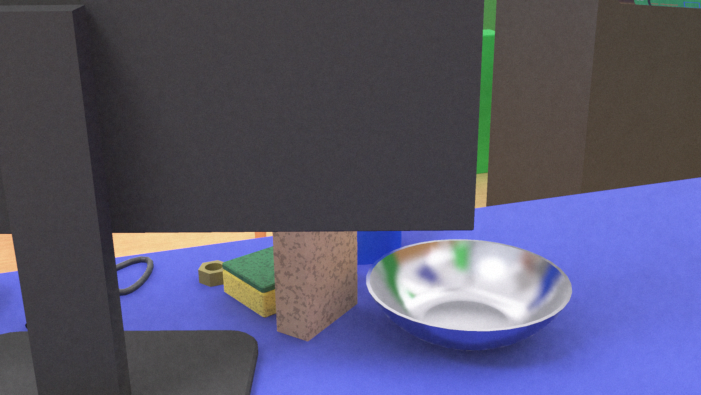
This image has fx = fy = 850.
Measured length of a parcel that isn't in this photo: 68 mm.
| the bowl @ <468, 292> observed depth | 744 mm |
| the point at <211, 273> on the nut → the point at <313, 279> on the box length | 139 mm |
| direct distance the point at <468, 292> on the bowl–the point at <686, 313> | 184 mm |
